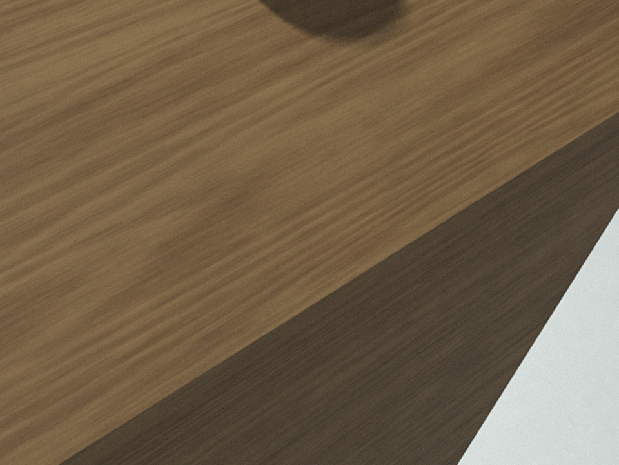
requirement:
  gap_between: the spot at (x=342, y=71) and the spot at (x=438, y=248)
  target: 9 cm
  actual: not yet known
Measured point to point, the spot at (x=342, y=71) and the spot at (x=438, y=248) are 8 cm apart.
